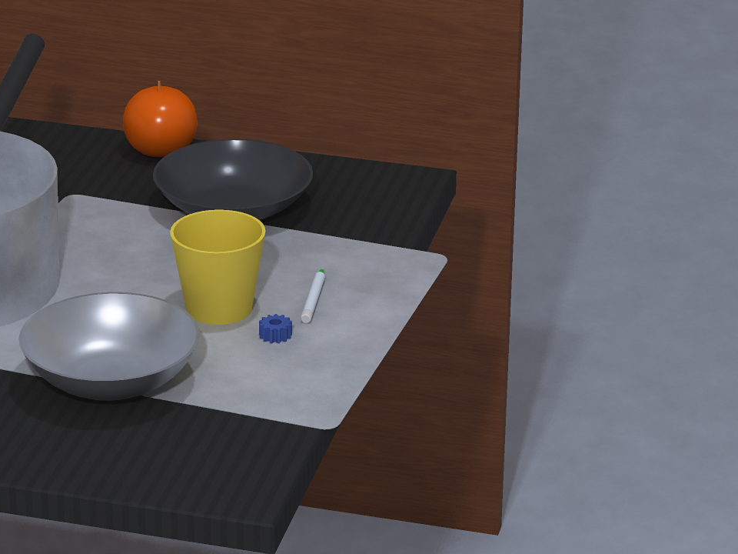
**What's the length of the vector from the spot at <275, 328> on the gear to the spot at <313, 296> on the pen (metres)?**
0.08 metres

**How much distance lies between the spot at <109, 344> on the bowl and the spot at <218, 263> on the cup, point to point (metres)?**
0.12 metres

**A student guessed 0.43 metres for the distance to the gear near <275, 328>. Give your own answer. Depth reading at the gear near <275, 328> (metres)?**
2.4 metres

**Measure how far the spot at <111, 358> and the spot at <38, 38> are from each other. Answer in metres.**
0.43 metres

